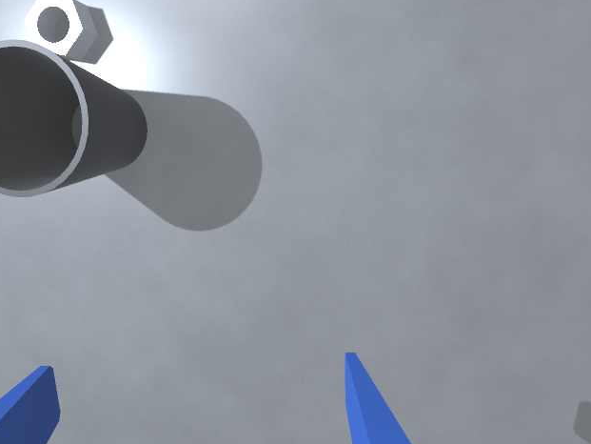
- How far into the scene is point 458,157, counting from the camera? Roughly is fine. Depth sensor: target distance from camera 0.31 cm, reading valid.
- Roughly 0.31 meters. The 0.31 cm figure must have the wrong number or unit.
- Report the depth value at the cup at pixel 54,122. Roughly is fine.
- It's 0.32 meters away.
